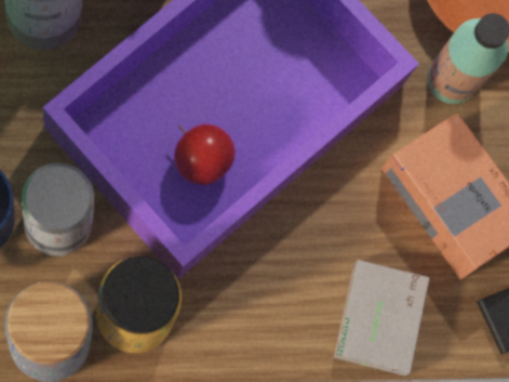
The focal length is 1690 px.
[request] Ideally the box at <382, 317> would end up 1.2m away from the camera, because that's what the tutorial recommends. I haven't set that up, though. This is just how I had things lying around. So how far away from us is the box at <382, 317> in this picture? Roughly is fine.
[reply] 1.6m.
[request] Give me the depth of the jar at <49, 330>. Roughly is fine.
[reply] 1.5m.
